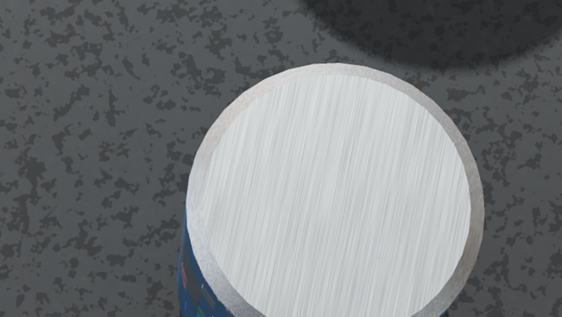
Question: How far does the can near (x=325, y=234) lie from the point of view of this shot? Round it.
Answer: 25 inches

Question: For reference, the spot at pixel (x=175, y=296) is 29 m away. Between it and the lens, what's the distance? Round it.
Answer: Roughly 29 inches. The 29 m figure must have the wrong number or unit.

